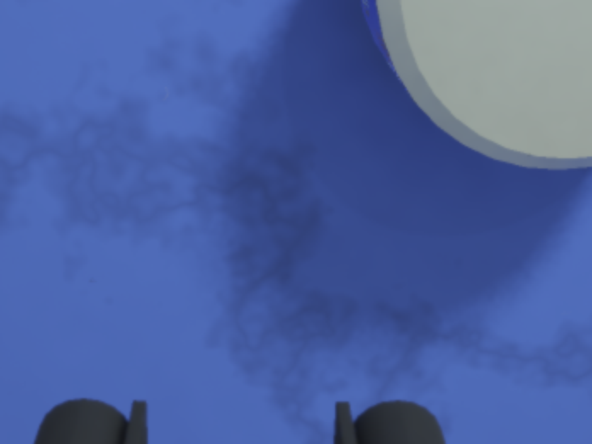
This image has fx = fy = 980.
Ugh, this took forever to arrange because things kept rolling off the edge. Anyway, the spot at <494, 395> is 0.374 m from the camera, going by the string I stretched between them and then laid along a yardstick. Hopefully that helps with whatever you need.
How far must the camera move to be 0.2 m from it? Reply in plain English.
That would be 0.174 m.
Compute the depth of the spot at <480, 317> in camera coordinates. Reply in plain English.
The spot at <480, 317> is at a depth of 0.359 m.
